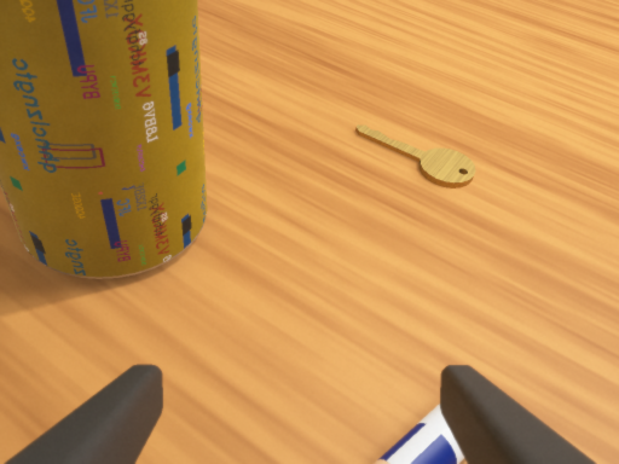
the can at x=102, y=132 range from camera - 15.1 cm
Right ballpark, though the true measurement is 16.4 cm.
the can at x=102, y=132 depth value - 16.4 cm
